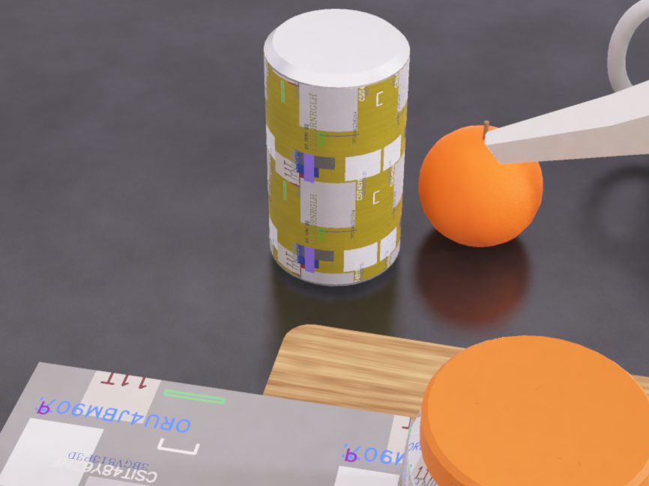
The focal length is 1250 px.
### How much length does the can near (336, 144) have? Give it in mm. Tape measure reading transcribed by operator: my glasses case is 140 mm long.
Around 133 mm long.

